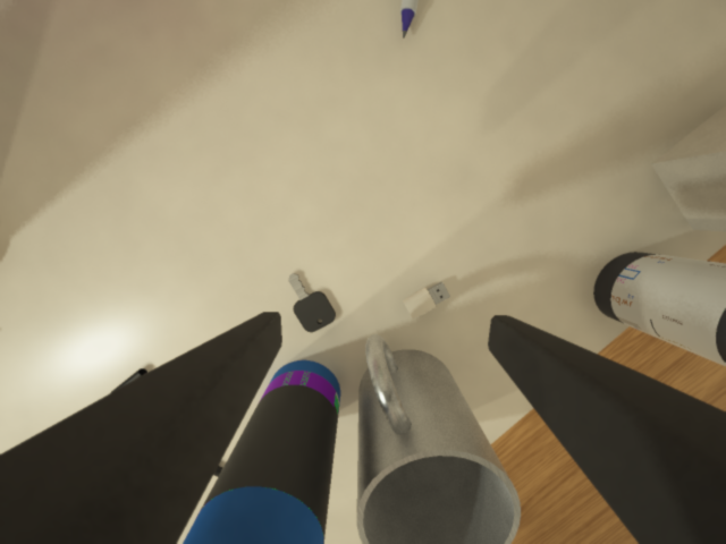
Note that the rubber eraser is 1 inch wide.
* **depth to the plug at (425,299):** 8 inches.
